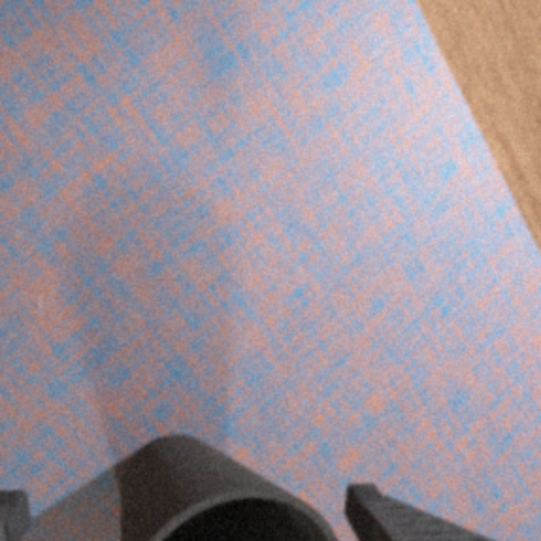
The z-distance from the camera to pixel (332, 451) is 26.5 cm.
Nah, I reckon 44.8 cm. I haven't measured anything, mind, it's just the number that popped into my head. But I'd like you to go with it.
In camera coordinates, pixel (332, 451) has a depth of 26.5 cm.
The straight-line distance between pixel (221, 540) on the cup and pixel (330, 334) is 11.7 cm.
